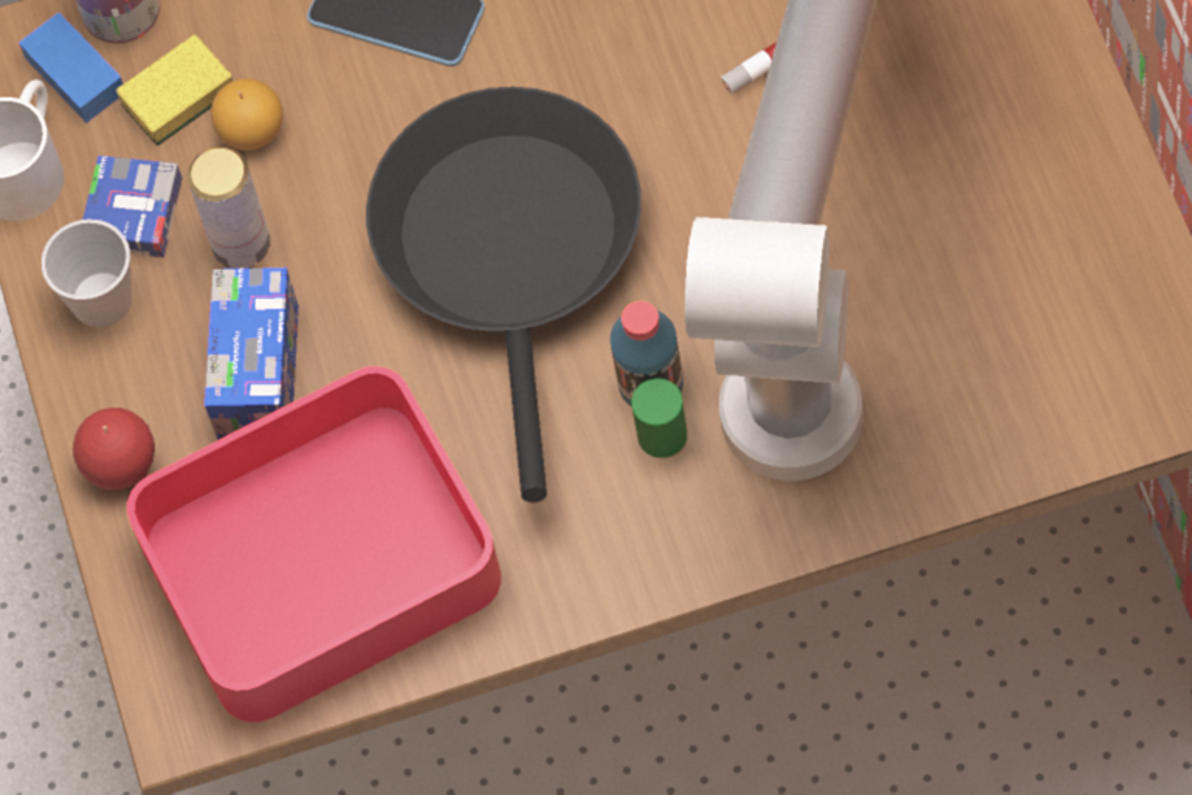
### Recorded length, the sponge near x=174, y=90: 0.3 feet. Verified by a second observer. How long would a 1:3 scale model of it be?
0.1 feet

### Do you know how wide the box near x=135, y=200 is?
0.3 feet

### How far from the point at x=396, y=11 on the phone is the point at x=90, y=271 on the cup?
1.2 feet

